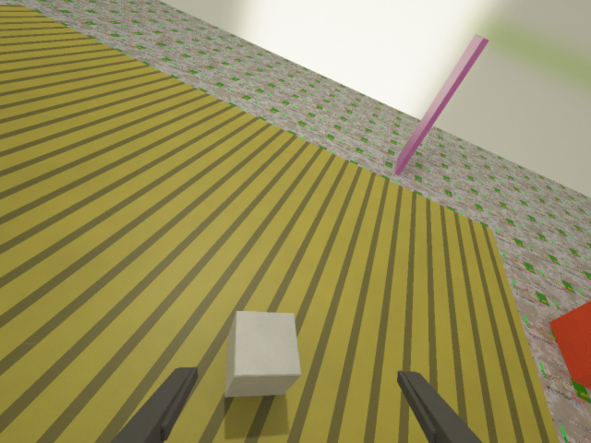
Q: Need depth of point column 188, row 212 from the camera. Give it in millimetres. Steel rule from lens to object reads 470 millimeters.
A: 470 millimeters
